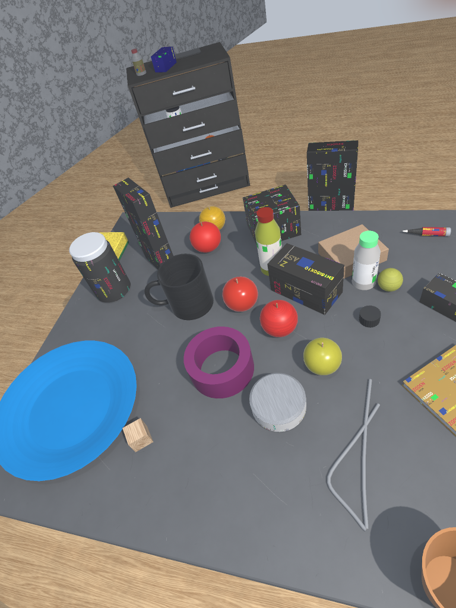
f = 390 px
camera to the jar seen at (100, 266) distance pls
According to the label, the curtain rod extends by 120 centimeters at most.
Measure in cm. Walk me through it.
Actual size ≈ 7.5 cm
Edges: (84, 277), (116, 256)
Apparent size = sqrt((116 - 84)^2 + (277 - 256)^2) = 38 px
Distance = focal length * actual size / apparent size = 390 * 7.5 / 38 = 77.0 cm
